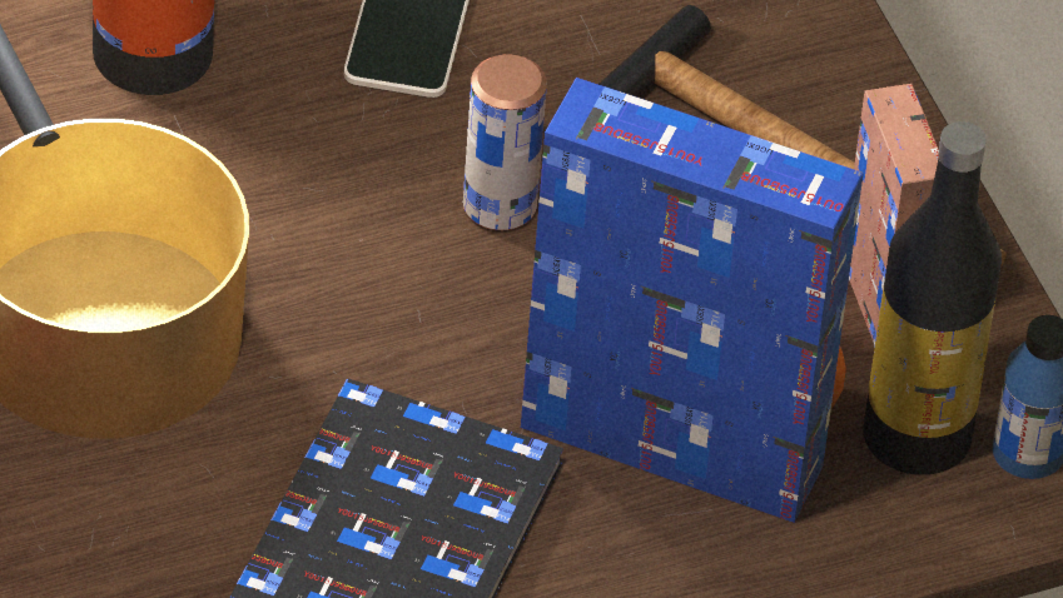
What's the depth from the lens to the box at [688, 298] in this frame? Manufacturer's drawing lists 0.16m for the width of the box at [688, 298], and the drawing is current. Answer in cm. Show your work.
Actual span ≈ 16.0 cm (given)
Opposite edges: (535, 249), (837, 350)
Span in pixels = √((837 − 535)² + (350 − 249)²) = 318 px
Focal length ≈ 6510 px
Depth = focal length × actual span / span in pixels = 6510 × 16.0 / 318 = 327.5 cm
